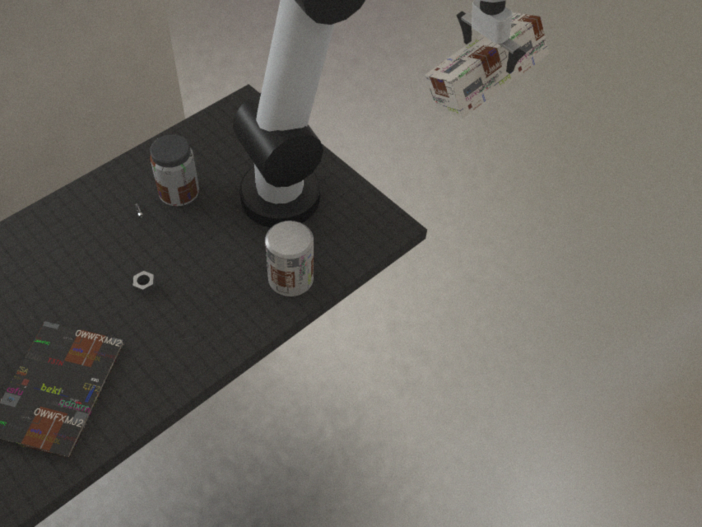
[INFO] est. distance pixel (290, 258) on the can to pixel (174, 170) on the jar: 11 inches
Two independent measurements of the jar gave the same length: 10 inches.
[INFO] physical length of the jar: 10 inches
